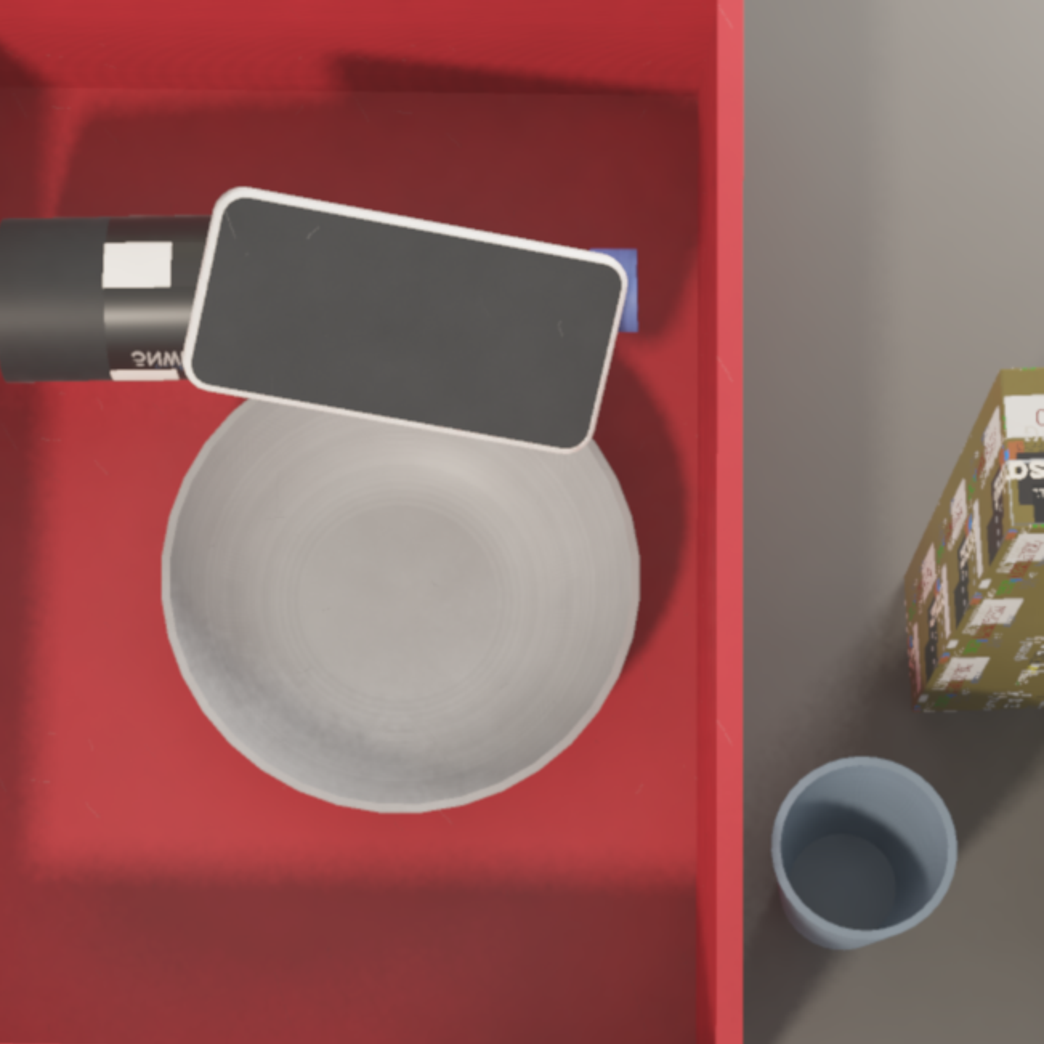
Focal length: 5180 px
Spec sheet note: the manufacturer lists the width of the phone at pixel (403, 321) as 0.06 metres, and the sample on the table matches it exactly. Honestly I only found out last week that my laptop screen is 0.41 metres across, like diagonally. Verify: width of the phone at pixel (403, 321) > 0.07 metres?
No
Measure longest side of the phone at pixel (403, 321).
Roughly 0.12 metres
